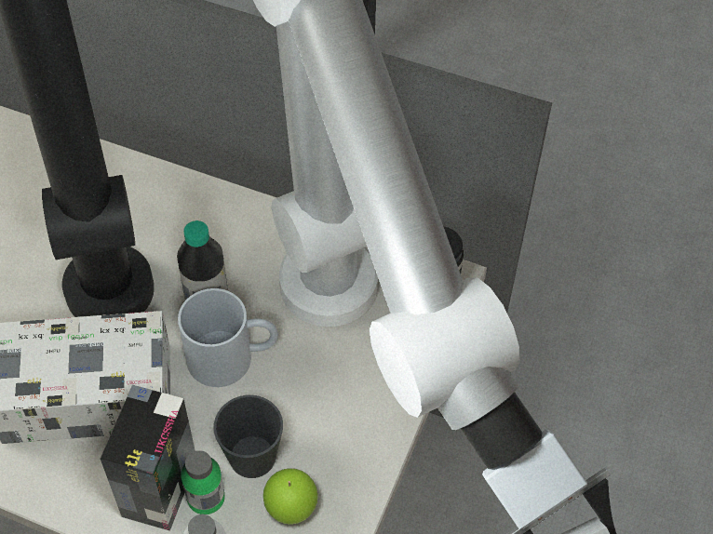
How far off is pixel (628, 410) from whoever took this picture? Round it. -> I'd say 8 ft.
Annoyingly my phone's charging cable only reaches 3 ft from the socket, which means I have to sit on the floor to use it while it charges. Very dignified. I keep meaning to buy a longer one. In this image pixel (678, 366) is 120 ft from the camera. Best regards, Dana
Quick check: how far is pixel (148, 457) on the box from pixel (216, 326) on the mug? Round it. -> Approximately 1 ft.
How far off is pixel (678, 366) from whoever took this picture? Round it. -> That 120 ft doesn't fit this picture. I'd estimate 8 ft.
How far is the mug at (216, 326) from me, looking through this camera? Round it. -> Close to 5 ft.
